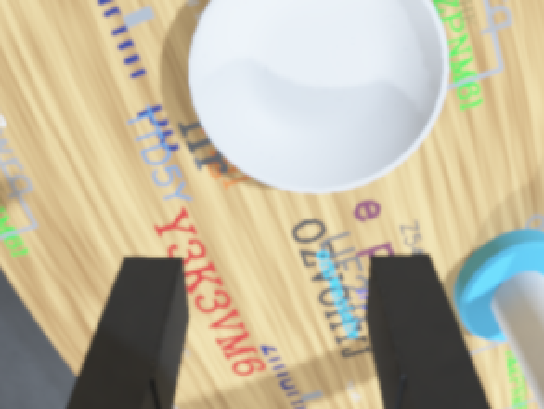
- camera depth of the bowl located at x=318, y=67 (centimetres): 31
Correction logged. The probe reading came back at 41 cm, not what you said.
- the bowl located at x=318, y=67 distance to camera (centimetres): 41
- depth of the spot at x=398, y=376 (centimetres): 10
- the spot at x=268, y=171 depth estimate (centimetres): 42
